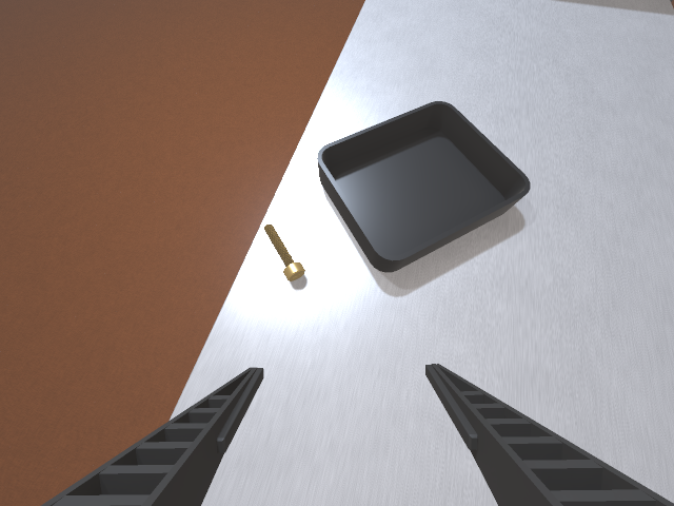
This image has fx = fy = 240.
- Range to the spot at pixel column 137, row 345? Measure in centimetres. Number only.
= 98.8
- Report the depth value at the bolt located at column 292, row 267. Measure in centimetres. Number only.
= 35.8
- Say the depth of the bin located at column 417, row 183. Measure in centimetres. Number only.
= 44.7
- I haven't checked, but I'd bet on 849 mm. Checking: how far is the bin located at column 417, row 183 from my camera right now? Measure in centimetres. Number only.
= 44.7
